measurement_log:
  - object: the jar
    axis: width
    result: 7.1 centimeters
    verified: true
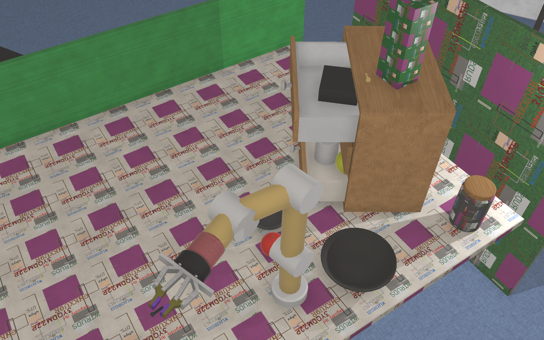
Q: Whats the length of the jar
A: 13.5 centimeters.
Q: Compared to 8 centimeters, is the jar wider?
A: No.
